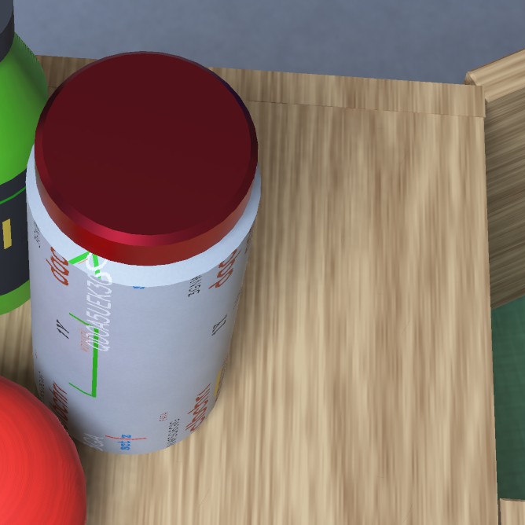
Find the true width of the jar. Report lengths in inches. 2.3
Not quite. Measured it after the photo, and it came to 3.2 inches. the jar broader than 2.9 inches Yep
